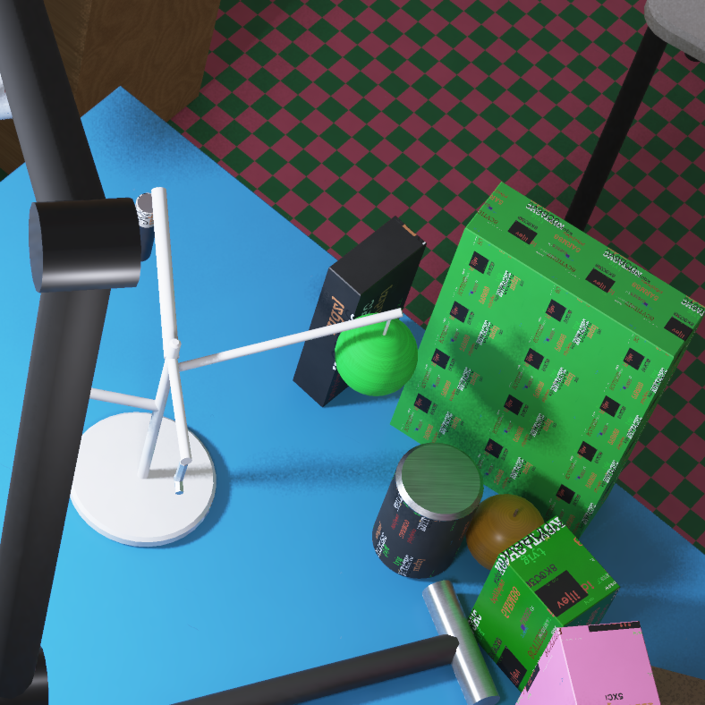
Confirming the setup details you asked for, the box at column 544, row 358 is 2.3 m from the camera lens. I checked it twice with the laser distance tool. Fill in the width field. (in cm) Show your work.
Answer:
Distance from the camera ≈ 230.0 cm, as given
Edges: (437, 299), (644, 427)
Apparent size = √((644 − 437)² + (427 − 299)²) = 243 px
Focal length ≈ 2830 px
True size = distance from the camera × apparent size / focal length = 230.0 × 243 / 2830 = 19.7 cm
